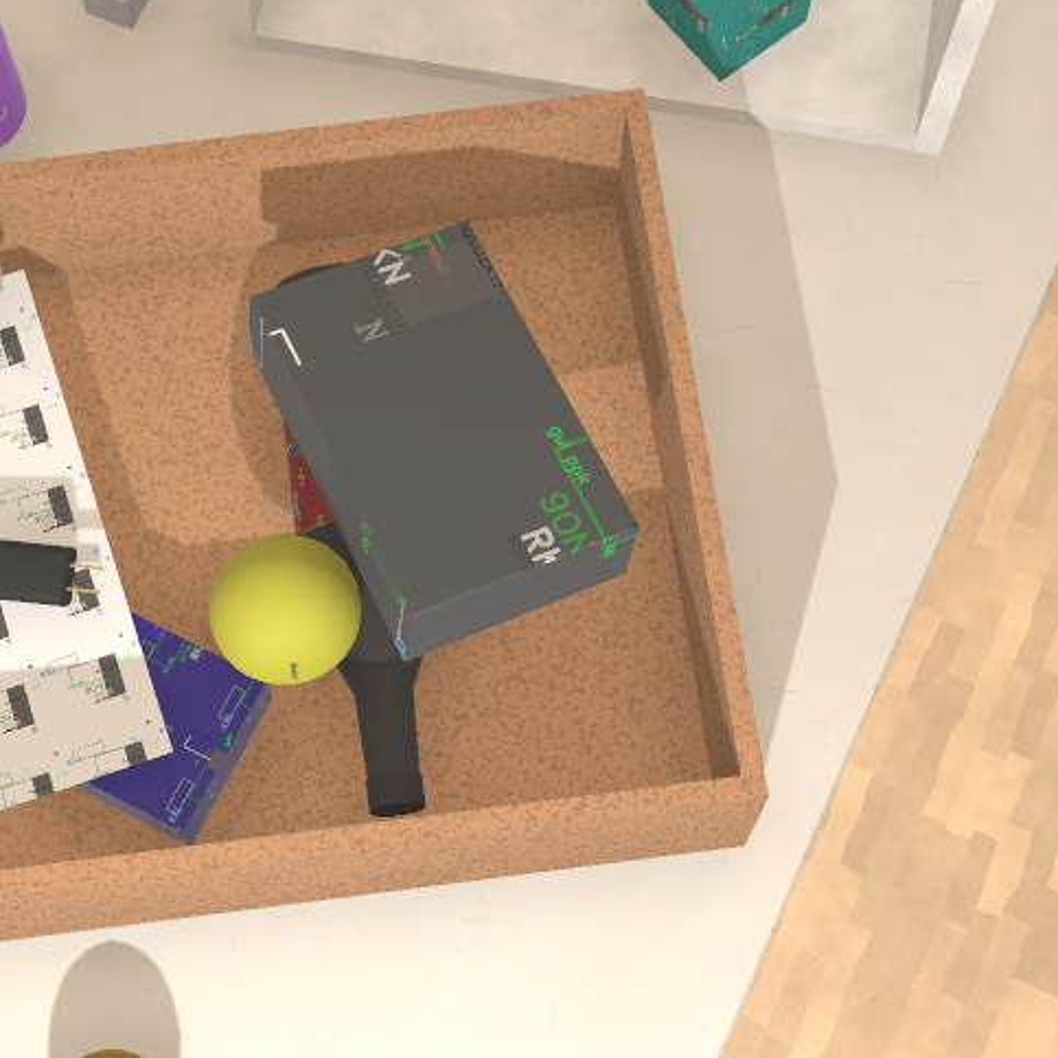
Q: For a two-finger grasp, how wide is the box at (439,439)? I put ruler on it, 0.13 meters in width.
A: 0.13 meters
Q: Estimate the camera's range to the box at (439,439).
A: 1.2 meters
